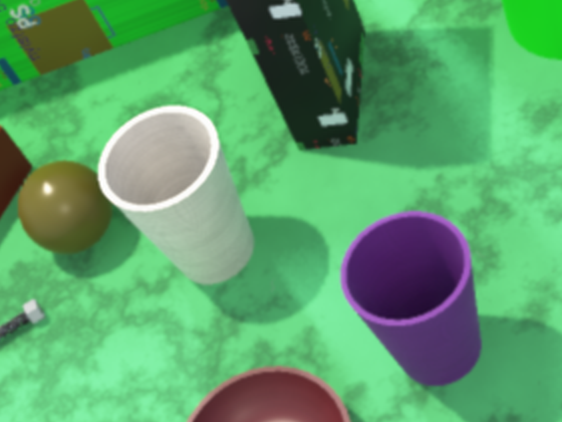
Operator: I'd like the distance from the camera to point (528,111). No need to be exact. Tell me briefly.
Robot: Depth: 80 centimeters.
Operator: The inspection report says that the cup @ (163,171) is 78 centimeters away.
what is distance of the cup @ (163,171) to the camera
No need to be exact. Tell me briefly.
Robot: Depth: 78 centimeters.
